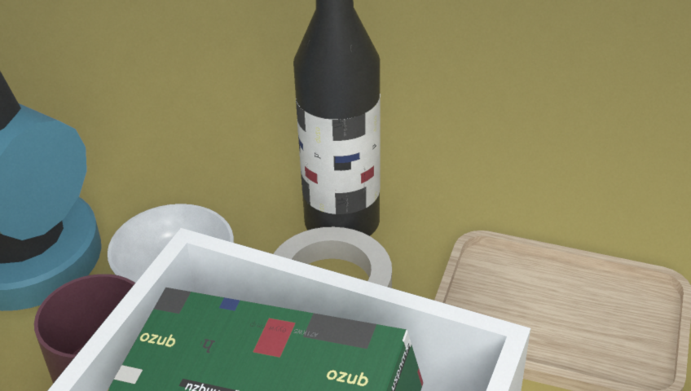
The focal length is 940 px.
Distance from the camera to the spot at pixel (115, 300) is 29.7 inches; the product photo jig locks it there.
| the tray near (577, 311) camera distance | 31.2 inches |
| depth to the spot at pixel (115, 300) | 29.7 inches |
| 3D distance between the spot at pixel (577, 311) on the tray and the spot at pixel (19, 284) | 18.5 inches |
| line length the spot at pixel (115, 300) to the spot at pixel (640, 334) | 16.9 inches |
